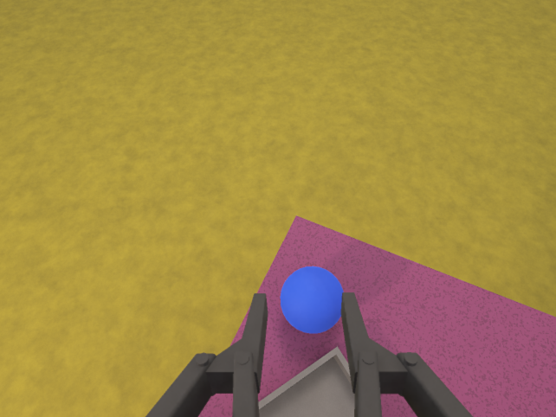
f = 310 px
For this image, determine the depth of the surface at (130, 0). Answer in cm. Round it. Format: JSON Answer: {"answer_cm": 206}
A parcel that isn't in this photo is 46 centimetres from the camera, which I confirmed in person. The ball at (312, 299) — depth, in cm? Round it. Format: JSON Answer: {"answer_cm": 29}
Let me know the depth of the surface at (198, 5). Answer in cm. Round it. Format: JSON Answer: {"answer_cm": 201}
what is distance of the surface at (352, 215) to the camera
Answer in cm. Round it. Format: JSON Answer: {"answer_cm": 117}
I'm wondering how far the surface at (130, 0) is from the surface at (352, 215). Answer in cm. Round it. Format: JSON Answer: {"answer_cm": 209}
